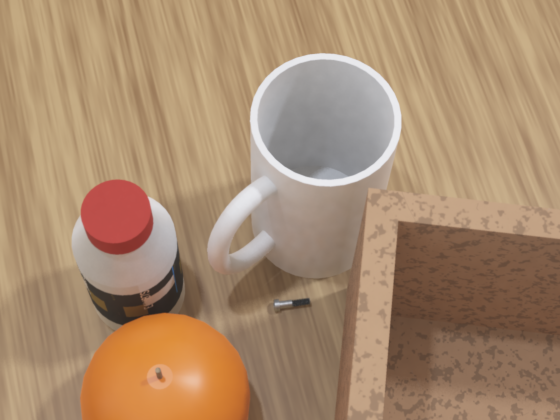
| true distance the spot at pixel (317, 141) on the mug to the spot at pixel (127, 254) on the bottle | 13.3cm |
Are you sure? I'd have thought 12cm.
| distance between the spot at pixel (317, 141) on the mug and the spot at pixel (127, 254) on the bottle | 13.3cm |
